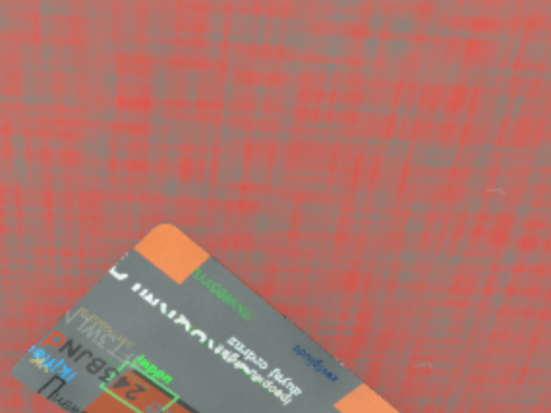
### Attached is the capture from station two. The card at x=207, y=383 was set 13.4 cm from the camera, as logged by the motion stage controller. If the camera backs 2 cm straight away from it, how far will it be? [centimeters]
15.4 cm

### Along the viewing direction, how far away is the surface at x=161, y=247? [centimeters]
~11.7 cm

